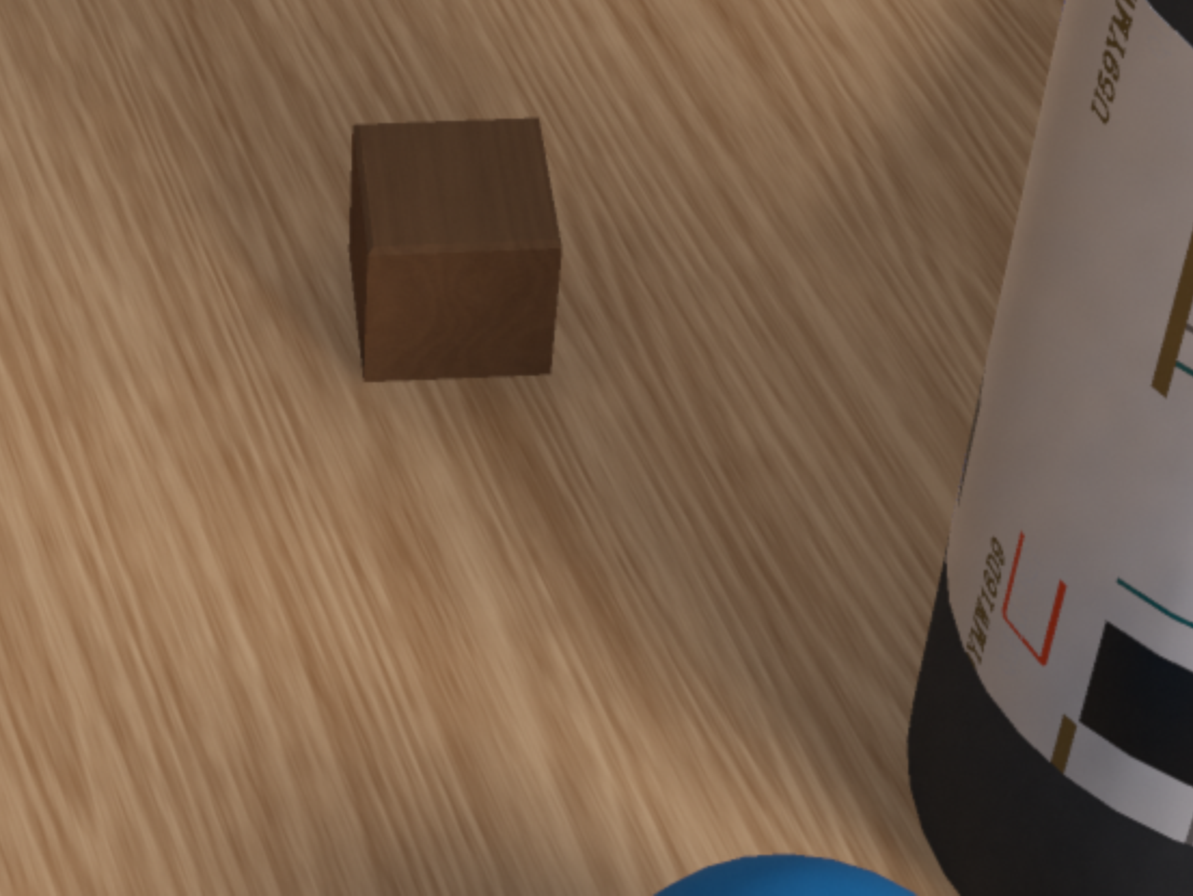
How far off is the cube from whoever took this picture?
50.9 centimetres
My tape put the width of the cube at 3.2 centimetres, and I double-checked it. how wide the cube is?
3.2 centimetres
